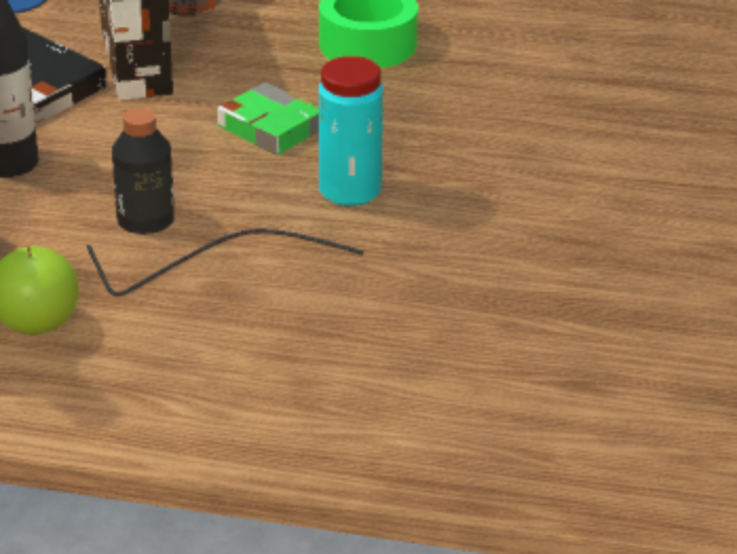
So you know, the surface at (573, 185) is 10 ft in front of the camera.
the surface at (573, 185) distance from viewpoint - 10 ft
